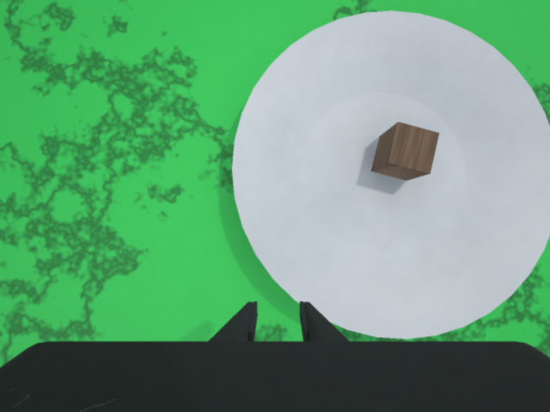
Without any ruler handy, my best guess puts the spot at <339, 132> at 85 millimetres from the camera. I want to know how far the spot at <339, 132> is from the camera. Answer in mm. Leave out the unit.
188

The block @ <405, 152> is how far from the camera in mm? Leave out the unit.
161

